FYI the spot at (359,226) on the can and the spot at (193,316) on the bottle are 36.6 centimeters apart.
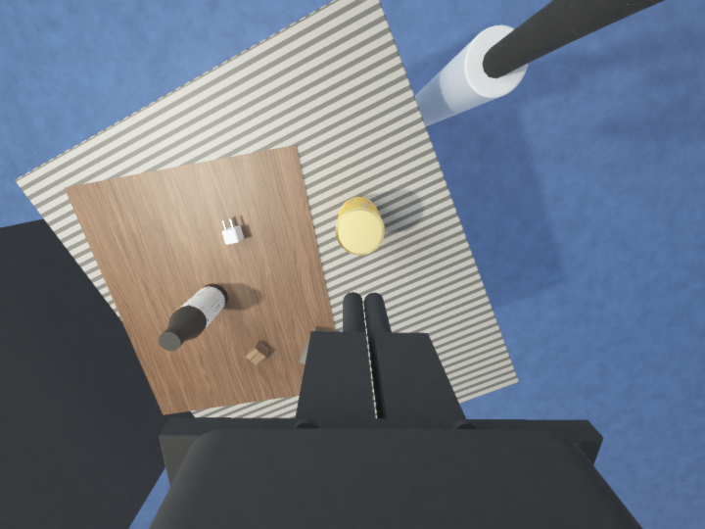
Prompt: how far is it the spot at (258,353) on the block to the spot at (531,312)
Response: 172.6 centimeters

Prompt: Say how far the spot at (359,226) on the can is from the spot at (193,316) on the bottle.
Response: 36.6 centimeters

